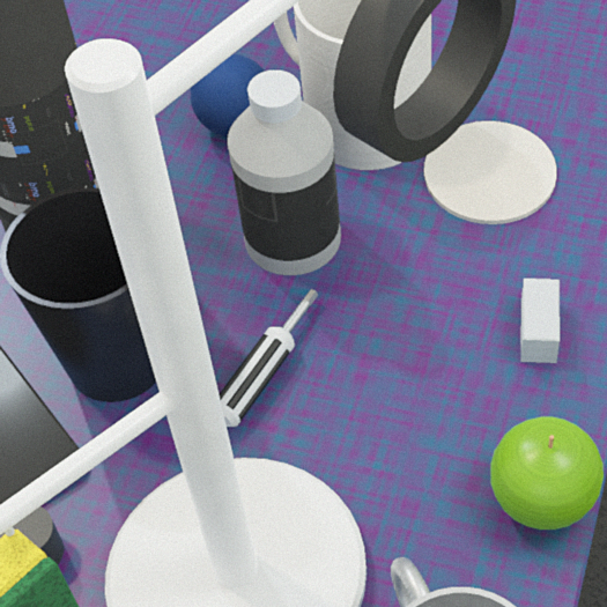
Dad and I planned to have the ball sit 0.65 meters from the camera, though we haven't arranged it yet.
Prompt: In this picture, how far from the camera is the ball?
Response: 0.923 meters

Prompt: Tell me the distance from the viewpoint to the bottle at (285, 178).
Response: 0.823 meters

